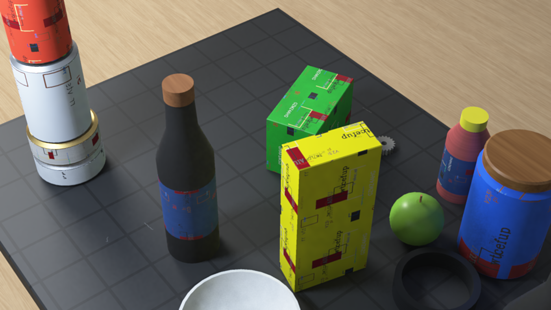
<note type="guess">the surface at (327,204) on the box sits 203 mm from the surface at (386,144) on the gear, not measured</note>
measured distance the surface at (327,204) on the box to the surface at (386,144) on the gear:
263 mm
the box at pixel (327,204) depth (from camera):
764 mm
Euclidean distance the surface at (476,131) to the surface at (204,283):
346 mm
